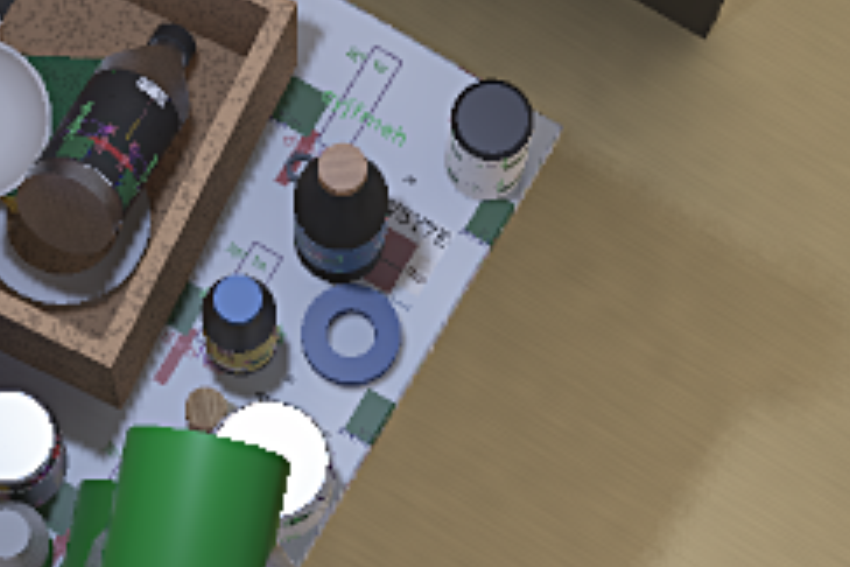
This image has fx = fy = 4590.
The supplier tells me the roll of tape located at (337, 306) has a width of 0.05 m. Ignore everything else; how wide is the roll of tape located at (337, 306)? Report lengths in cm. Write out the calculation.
True span ≈ 5.0 cm (from the question)
Answer: 5.0 cm
